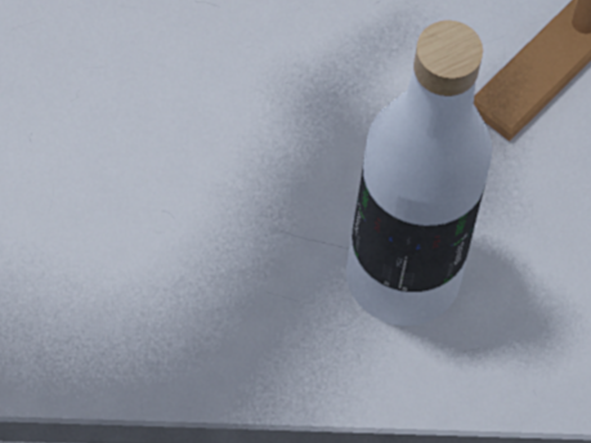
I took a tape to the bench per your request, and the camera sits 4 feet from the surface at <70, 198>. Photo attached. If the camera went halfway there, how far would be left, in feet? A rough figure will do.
2 feet

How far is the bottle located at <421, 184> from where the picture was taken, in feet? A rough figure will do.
approximately 4 feet

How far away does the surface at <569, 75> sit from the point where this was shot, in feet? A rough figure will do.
approximately 4 feet

